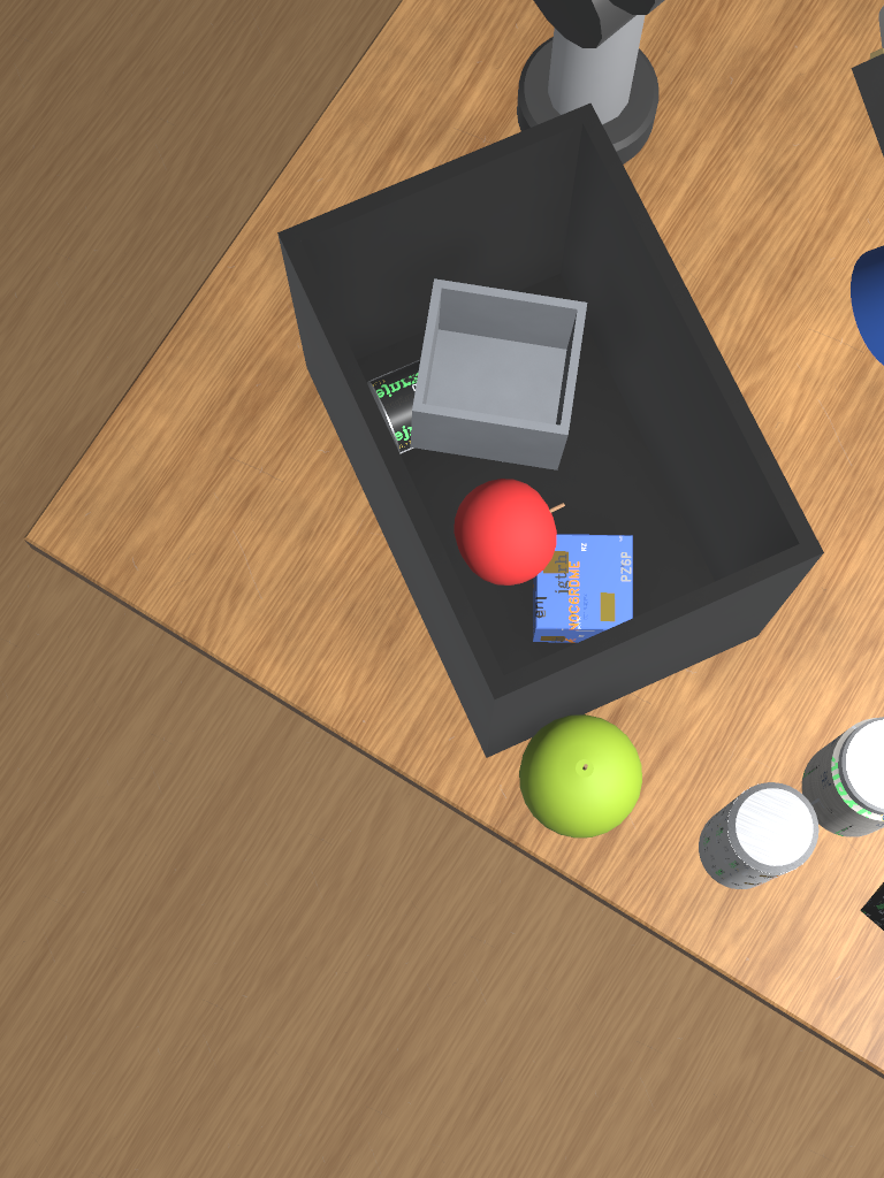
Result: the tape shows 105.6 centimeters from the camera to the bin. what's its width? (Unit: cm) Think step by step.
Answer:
Distance from the camera = 105.6 cm (from the question)
Opposite edges: (420, 362), (574, 386)
Size in the image = √((574 - 420)² + (386 - 362)²) = 156 px
Focal length ≈ 1800 px
Real size = distance from the camera · size in the image / focal length = 105.6 · 156 / 1800 = 9.2 cm
